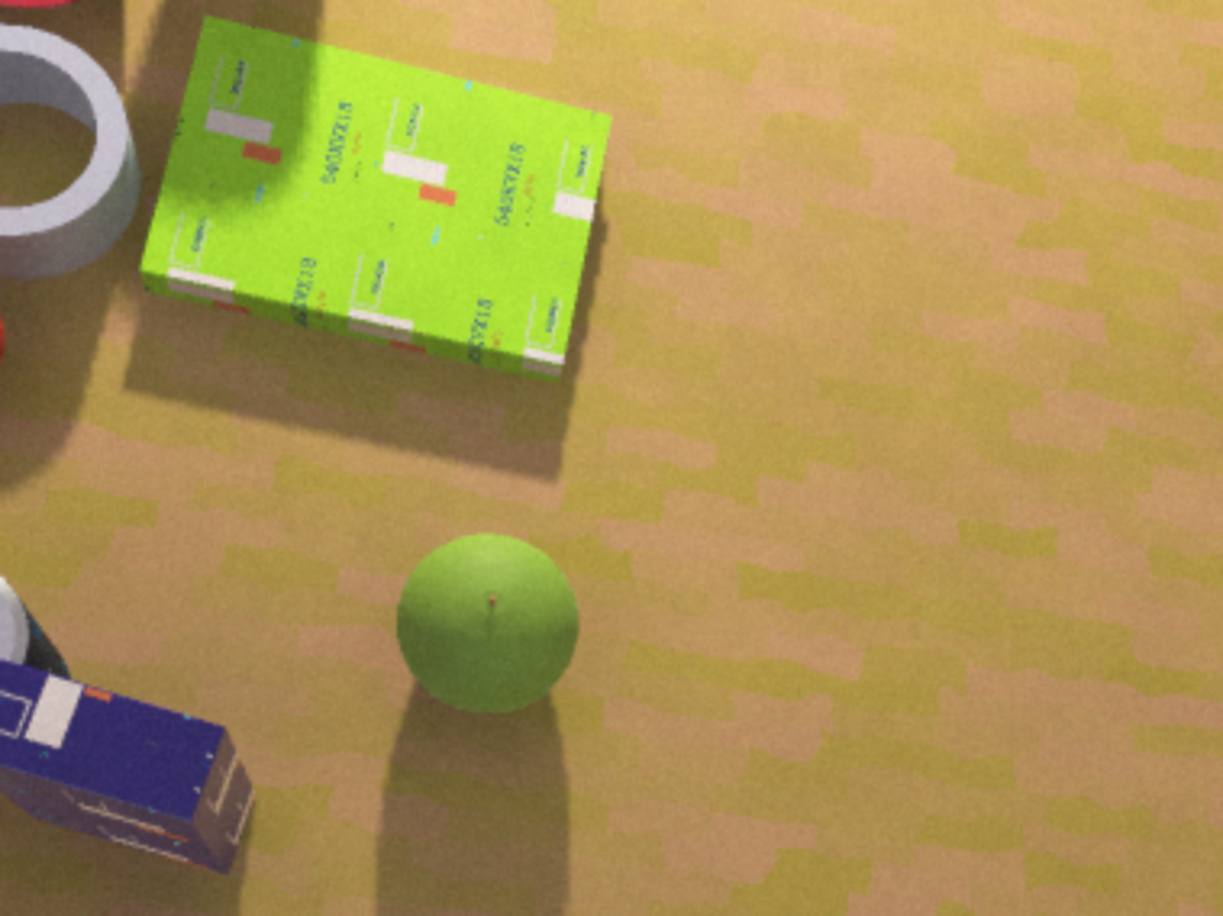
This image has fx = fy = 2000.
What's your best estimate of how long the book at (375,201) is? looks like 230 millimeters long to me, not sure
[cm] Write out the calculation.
Depth ~ 95.0 cm
Edges: (172, 152), (582, 253)
Apparent size = sqrt((582 - 172)**2 + (253 - 152)**2) = 422 px
Actual size = depth * apparent size / focal length = 95.0 * 422 / 2000 = 20.0 cm
